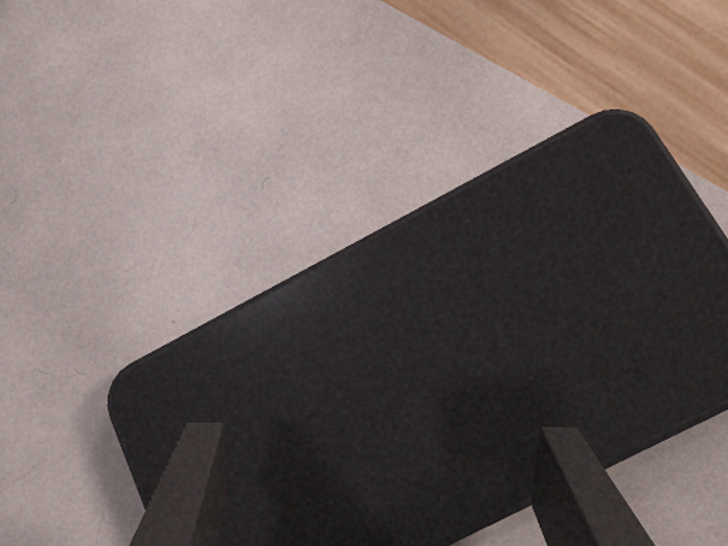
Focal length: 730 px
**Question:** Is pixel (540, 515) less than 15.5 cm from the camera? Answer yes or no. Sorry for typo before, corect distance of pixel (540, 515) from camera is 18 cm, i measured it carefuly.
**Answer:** no

